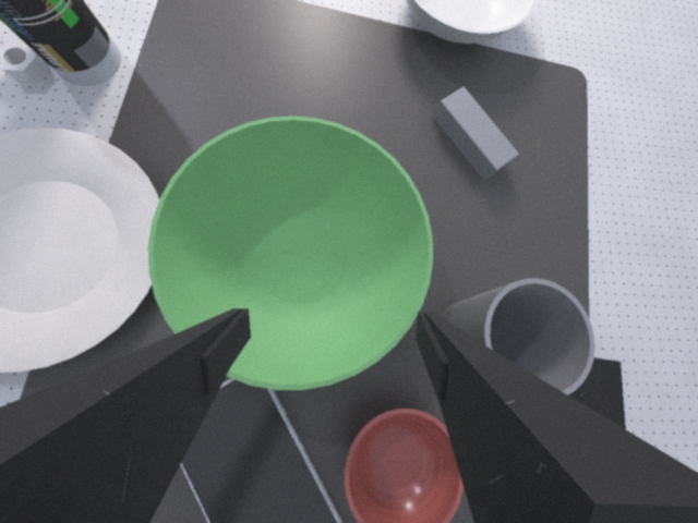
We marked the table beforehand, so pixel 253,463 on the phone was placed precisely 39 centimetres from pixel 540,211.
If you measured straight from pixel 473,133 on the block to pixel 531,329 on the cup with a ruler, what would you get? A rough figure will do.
The vector from pixel 473,133 on the block to pixel 531,329 on the cup has a length of 21 centimetres.
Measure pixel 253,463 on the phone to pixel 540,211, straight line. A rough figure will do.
The 3D distance between pixel 253,463 on the phone and pixel 540,211 comes to 39 centimetres.
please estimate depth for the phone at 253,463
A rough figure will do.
In camera coordinates, the phone at 253,463 has a depth of 25 centimetres.
